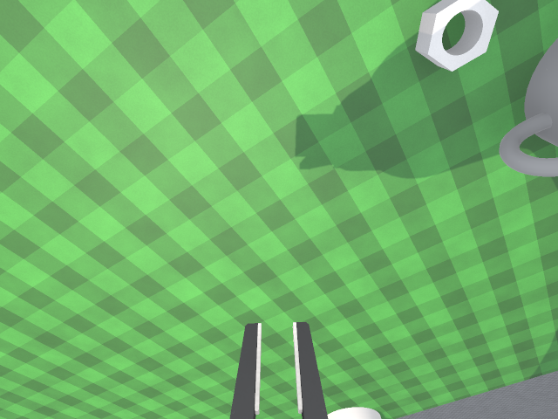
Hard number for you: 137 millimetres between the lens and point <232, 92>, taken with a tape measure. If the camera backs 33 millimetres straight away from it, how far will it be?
170 millimetres

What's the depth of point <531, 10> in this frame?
Approx. 124 millimetres

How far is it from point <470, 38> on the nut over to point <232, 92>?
Approx. 100 millimetres

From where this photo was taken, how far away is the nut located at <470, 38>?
Approx. 123 millimetres

